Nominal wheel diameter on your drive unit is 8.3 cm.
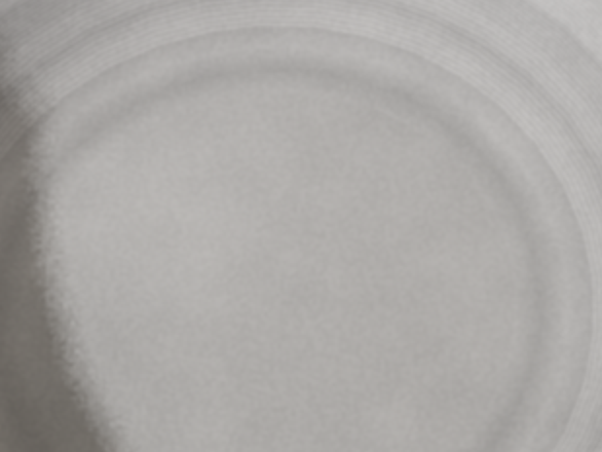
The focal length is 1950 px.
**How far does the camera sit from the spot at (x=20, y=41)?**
The spot at (x=20, y=41) sits 32.1 cm from the camera.

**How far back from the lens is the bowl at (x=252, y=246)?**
The depth of the bowl at (x=252, y=246) is 30.8 cm.

